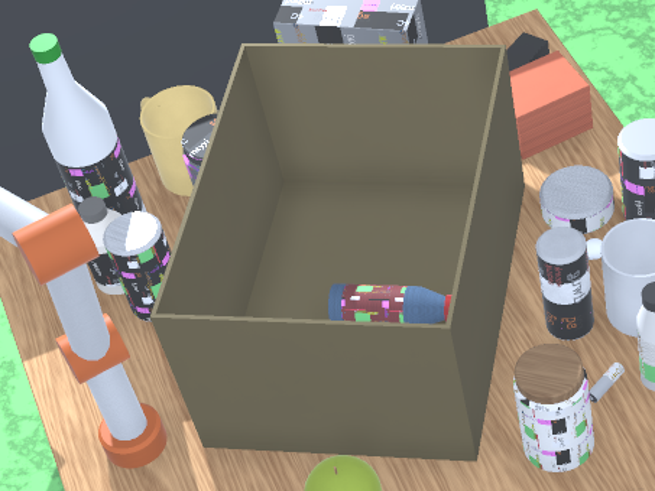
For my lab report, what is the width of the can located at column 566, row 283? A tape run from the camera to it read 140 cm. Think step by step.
Distance from the camera = 140.0 cm (from the question)
Opposite edges: (541, 286), (589, 281)
Span in pixels = √((589 - 541)² + (286 - 281)²) = 48 px
Focal length ≈ 1720 px
Real span = distance from the camera × span in pixels / focal length = 140.0 × 48 / 1720 = 3.9 cm
